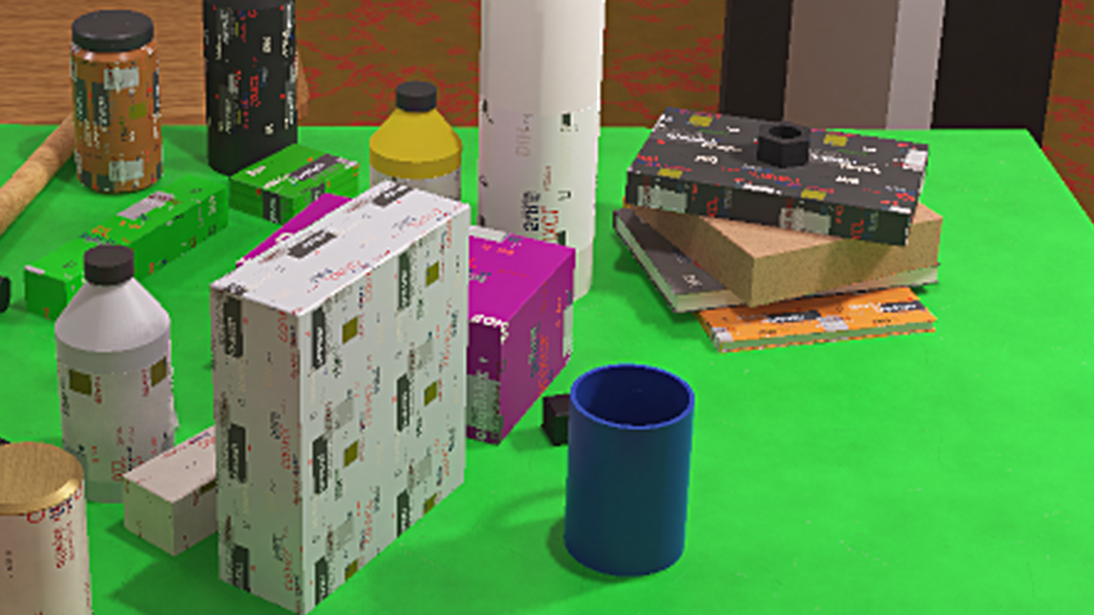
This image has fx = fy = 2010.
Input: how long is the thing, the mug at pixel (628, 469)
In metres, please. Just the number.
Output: 0.124
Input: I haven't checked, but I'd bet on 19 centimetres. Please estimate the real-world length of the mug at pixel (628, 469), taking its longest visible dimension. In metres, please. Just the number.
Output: 0.124
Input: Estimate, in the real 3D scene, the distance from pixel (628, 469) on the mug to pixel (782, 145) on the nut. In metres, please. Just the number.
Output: 0.404
